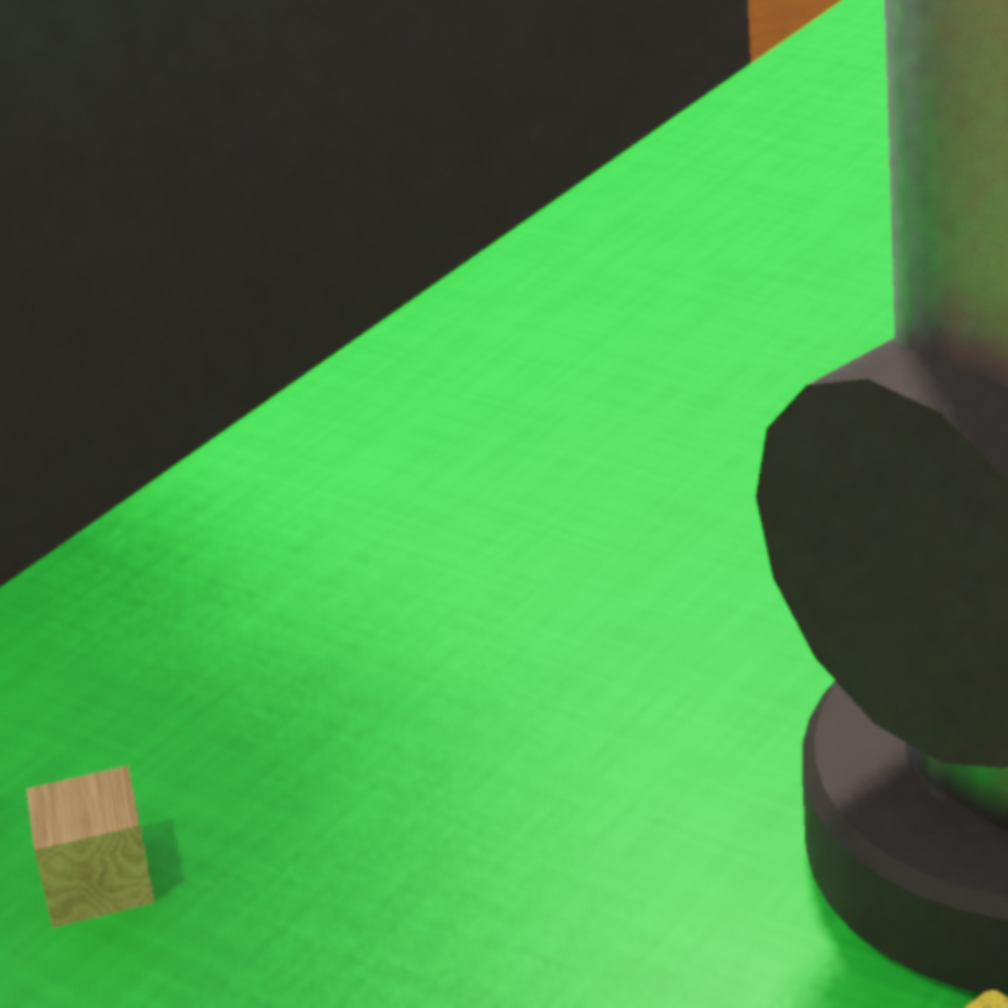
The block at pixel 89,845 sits 702 mm from the camera.
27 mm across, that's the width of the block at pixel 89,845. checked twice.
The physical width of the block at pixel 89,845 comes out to 27 mm.
